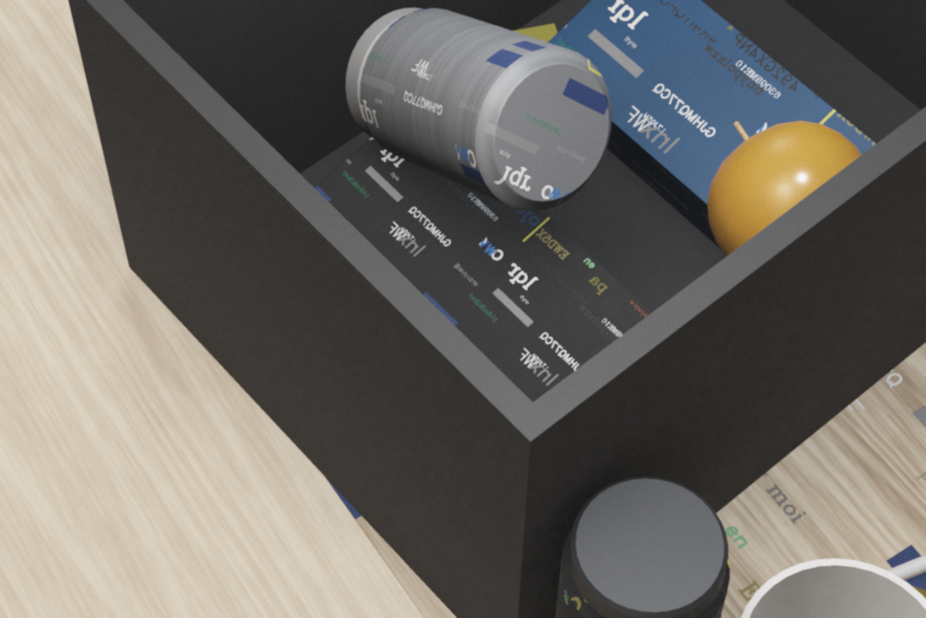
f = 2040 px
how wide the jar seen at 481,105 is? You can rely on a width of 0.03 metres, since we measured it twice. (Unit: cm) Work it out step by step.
Physical size = 3.0 cm (your figure)
No estimate is needed, so the answer is 3.0 cm.
